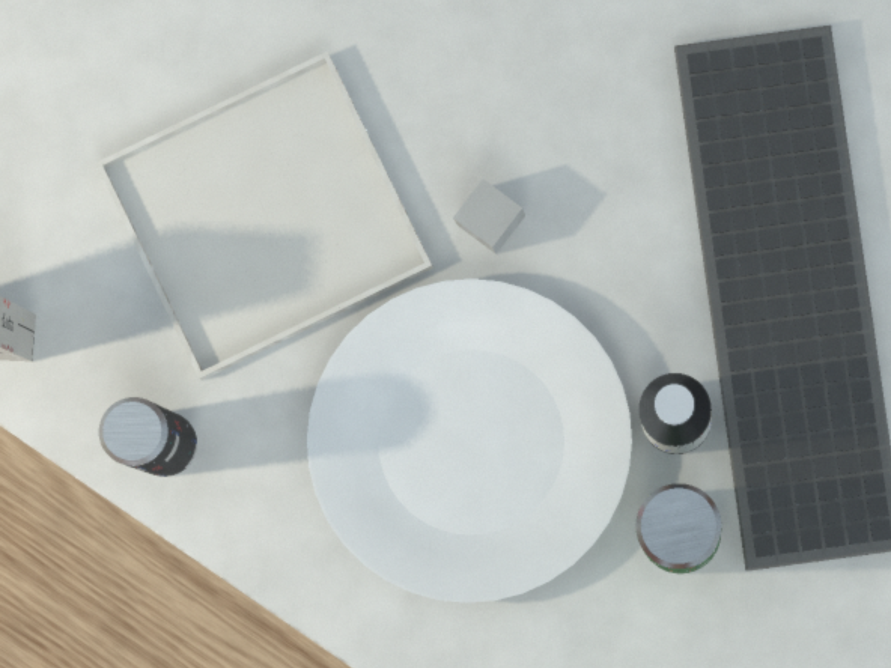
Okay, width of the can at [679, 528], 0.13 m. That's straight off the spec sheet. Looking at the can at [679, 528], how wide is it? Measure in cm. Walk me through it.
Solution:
Actual size = 13.0 cm (as stated)
Answer: 13.0 cm
